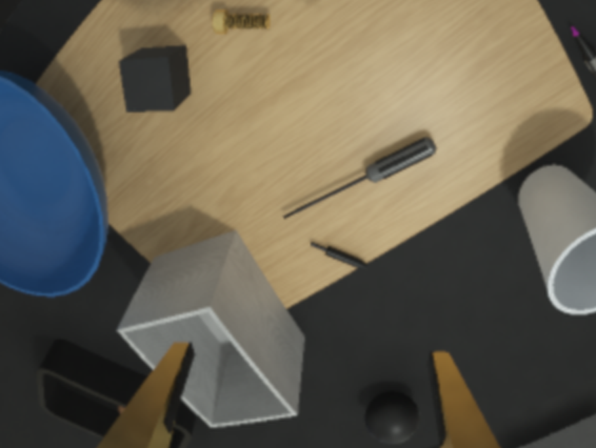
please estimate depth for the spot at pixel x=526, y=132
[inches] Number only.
11.3
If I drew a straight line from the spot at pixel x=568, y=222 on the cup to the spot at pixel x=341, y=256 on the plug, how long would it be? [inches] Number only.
6.7
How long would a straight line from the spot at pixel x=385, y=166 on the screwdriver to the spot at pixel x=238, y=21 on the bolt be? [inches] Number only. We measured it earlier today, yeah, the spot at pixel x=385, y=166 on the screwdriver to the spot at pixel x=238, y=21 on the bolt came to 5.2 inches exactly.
5.2
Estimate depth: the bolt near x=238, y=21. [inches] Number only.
10
